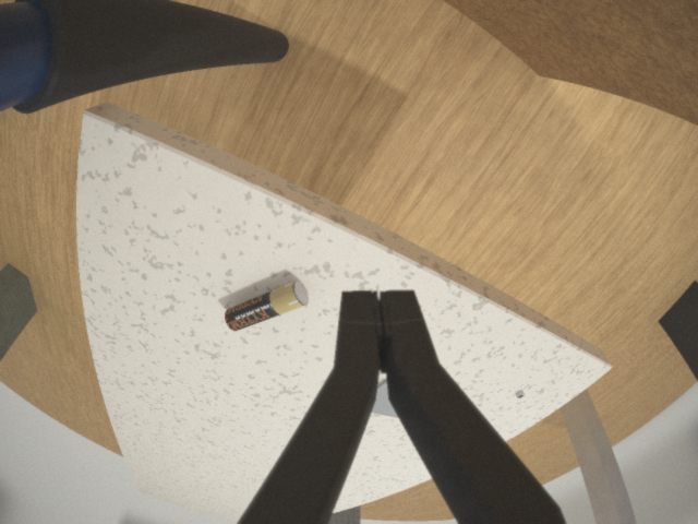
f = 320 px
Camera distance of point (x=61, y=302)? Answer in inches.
50

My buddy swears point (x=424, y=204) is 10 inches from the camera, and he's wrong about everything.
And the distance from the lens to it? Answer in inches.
37

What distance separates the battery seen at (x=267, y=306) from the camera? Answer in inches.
8

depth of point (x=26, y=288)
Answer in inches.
46

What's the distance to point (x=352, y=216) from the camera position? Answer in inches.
9

